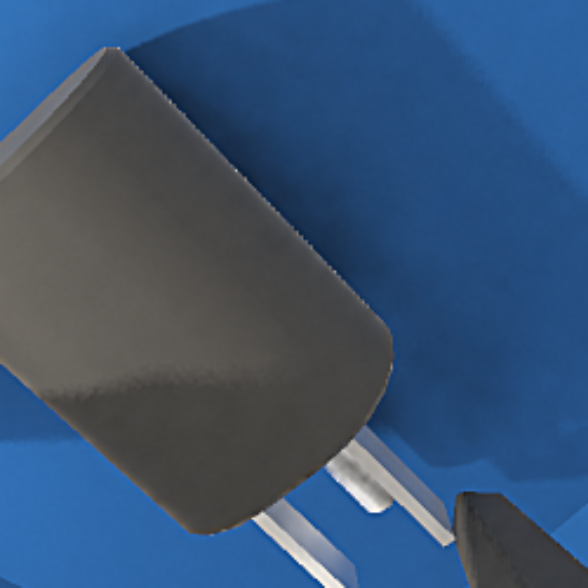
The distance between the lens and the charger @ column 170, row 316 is 9.6 cm.
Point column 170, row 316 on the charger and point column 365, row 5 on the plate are 4.1 cm apart.
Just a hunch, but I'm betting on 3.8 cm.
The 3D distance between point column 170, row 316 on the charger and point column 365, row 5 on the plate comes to 4.1 cm.
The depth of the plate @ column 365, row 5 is 11.1 cm.
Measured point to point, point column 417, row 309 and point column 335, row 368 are 2.7 cm apart.
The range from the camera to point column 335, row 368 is 10.3 cm.
